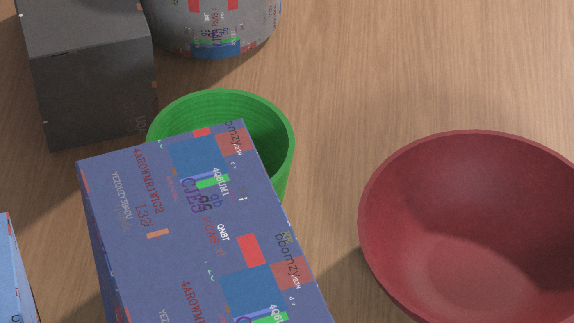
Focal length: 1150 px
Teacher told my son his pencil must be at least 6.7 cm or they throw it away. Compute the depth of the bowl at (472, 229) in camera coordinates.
62.7 cm

